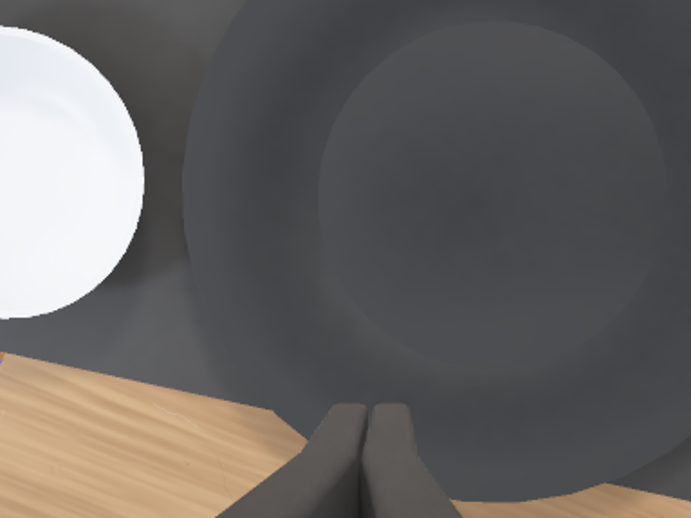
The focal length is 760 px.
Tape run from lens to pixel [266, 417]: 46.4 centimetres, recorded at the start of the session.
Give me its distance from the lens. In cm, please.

46.4 centimetres.

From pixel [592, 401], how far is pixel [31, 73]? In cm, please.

Roughly 36.5 centimetres.

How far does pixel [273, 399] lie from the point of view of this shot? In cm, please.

Roughly 43.7 centimetres.

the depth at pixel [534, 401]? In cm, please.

Roughly 43 centimetres.

